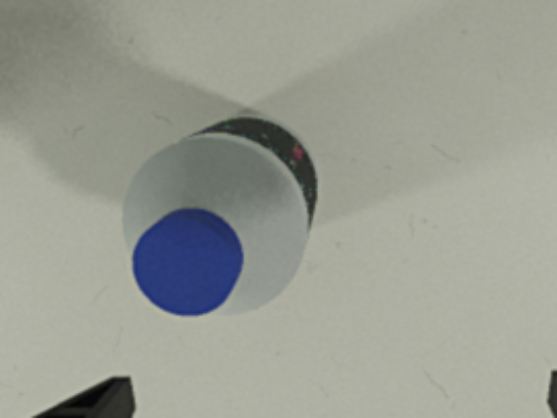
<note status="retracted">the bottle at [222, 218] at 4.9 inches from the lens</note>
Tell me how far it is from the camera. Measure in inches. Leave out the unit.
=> 7.1
